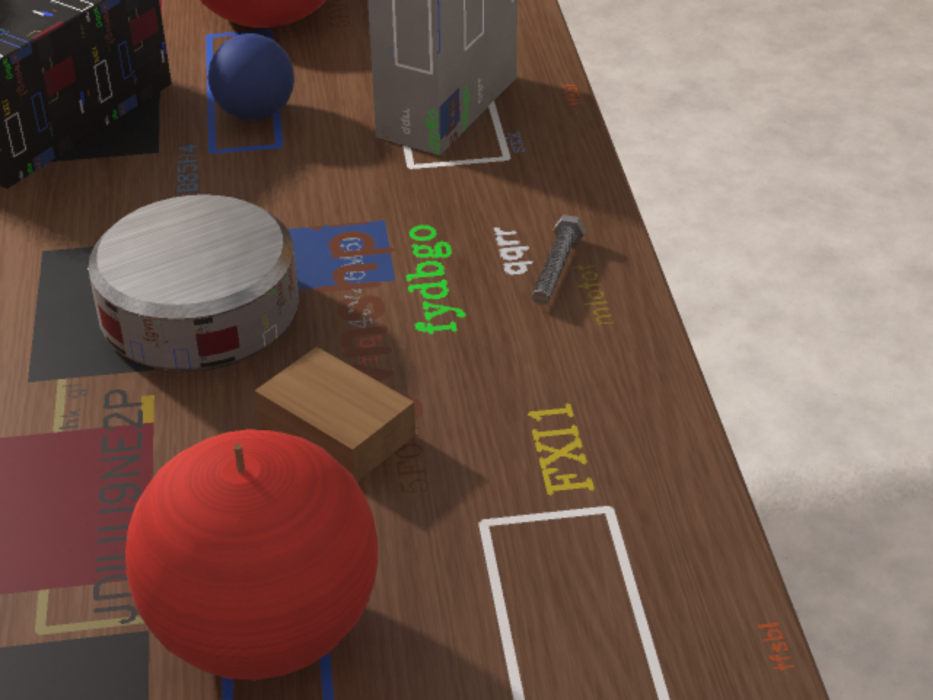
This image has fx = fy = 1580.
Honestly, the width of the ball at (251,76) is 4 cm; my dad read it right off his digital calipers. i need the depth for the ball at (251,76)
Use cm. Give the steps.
Real span = 4.0 cm (from the question)
Edge pixels: (209, 77), (293, 77)
Span in the image = 293 - 209 = 84 px
Distance = focal length * real span / span in the image = 1580 * 4.0 / 84 = 75.2 cm
